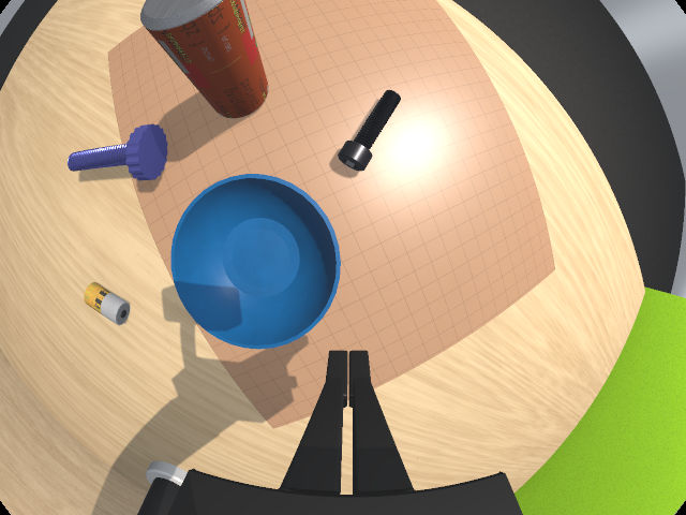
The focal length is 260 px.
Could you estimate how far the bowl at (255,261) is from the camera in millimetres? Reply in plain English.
That's 208 mm.
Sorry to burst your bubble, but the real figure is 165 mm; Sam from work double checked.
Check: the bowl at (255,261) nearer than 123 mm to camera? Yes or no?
no
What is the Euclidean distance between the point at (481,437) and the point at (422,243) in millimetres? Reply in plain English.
It comes to 248 mm.
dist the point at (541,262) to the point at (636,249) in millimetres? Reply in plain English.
Straight line: 1878 mm.
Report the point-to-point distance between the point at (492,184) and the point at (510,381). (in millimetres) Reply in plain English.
202 mm
